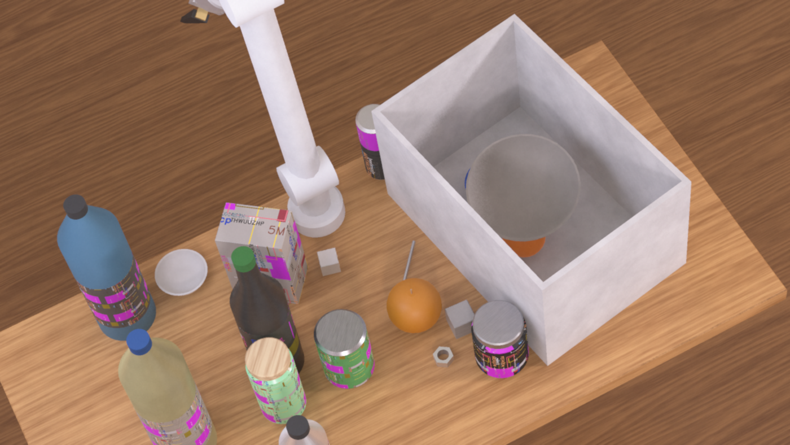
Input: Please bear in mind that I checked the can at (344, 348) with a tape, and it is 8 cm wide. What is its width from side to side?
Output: 8 cm
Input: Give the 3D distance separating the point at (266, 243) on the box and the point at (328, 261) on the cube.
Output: 17 cm
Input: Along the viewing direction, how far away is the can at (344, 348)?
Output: 278 cm
